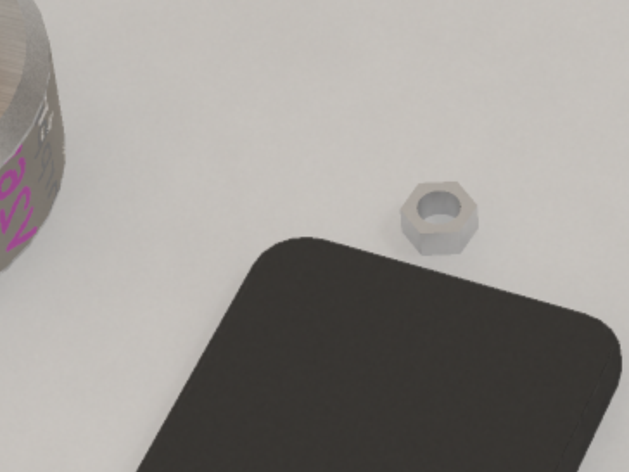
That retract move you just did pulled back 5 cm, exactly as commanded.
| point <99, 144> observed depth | 76 cm |
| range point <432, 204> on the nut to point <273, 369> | 5 cm |
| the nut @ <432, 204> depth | 74 cm |
